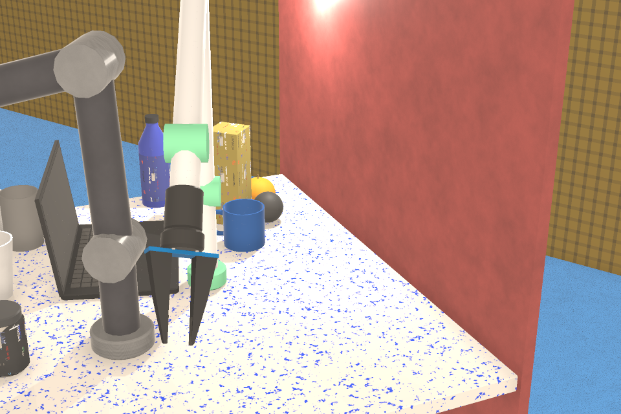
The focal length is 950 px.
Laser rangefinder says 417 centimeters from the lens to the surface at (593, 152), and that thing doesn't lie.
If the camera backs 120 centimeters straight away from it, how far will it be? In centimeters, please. That would be 537 centimeters.
